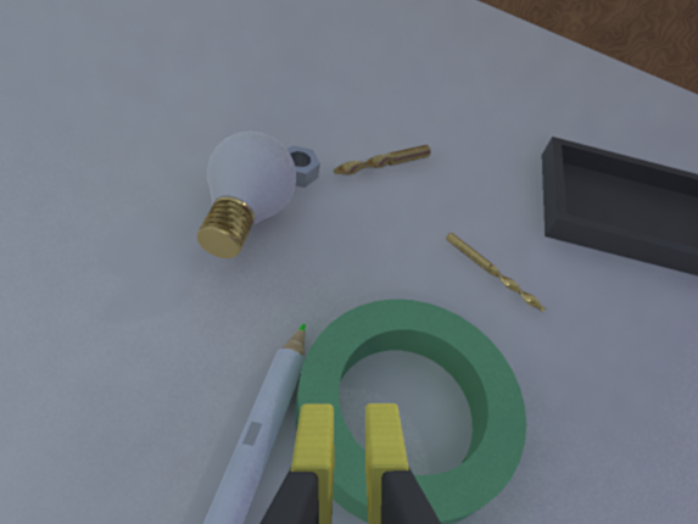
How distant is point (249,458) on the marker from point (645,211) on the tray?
From point (645,211) on the tray to point (249,458) on the marker it is 347 mm.
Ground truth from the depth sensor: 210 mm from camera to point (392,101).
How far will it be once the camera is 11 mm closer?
It works out to 199 mm.
